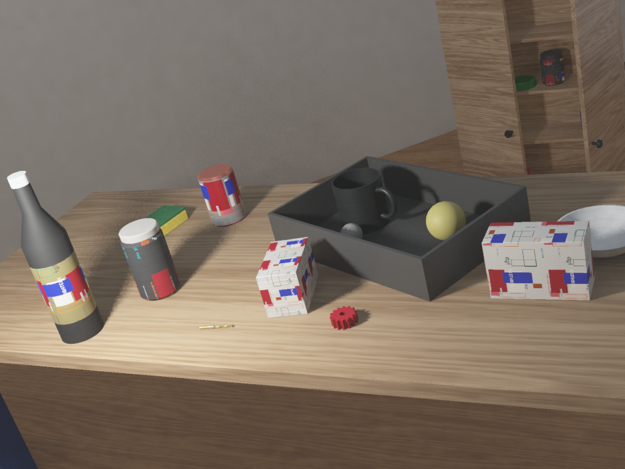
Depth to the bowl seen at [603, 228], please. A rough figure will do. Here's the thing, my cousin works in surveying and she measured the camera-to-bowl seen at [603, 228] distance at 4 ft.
4 ft.
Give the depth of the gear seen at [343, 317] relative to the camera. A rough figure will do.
4 ft.
